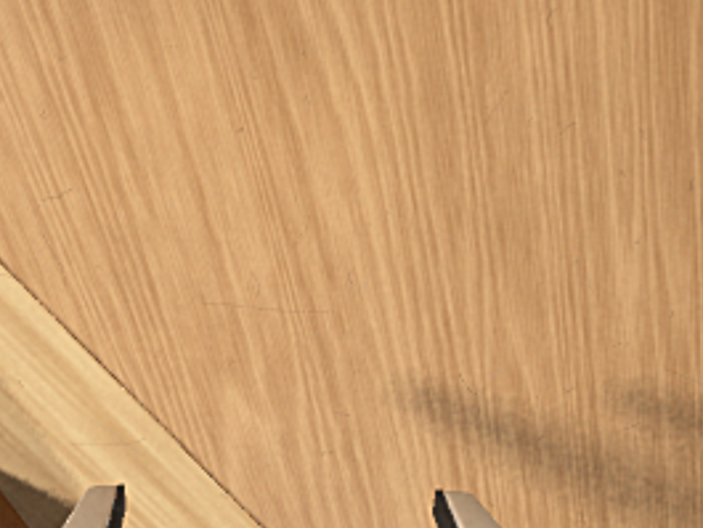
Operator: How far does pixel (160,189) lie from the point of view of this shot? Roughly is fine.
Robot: 21 cm
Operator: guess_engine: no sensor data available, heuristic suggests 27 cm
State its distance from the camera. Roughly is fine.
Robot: 21 cm
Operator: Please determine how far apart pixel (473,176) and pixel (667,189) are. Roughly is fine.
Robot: 6 cm
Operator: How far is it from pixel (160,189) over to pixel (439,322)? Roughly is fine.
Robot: 10 cm
